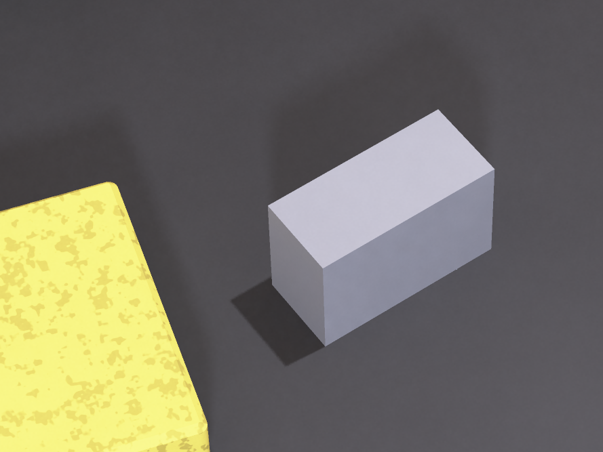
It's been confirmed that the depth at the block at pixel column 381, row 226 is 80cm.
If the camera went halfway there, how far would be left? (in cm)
40
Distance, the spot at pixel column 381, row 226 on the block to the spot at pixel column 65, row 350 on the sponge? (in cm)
8.9
